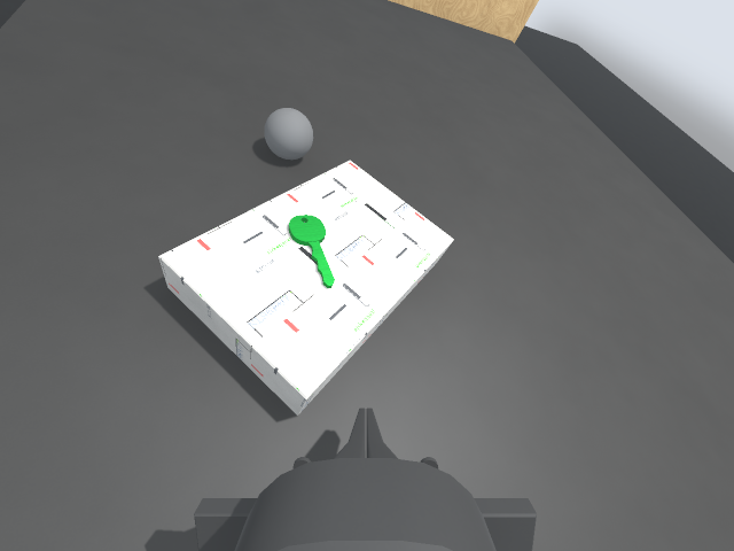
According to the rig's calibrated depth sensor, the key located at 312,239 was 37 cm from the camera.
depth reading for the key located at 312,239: 37 cm
